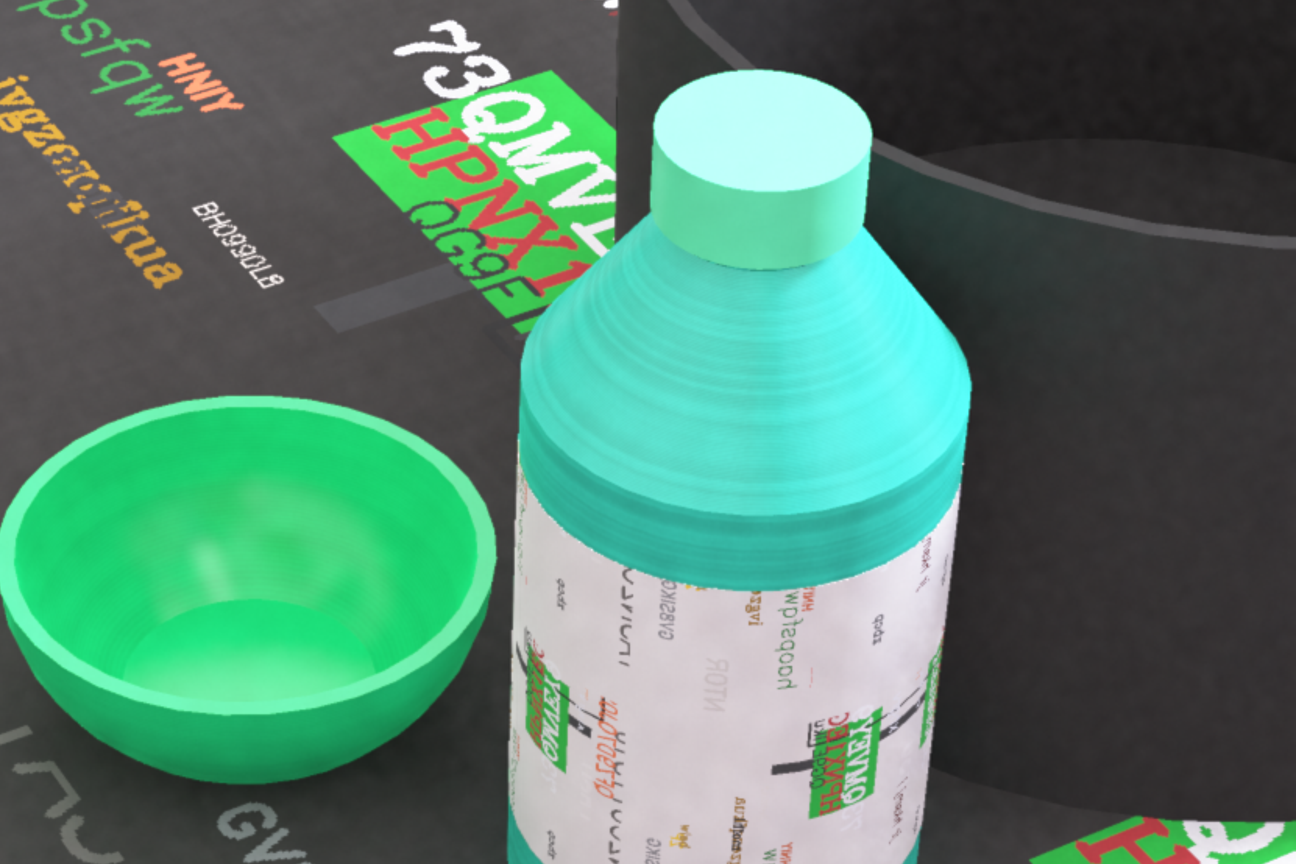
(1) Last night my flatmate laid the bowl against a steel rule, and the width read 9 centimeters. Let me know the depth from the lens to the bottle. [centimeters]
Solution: Approximately 66.9 centimetres.
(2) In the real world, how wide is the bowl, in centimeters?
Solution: 9 centimetres.
